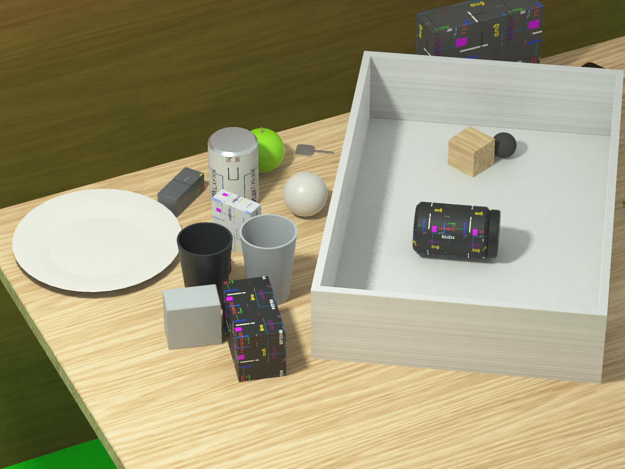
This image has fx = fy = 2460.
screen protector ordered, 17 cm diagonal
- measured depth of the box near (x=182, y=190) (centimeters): 366
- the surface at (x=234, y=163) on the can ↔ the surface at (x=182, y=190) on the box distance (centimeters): 10
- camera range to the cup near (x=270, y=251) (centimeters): 342
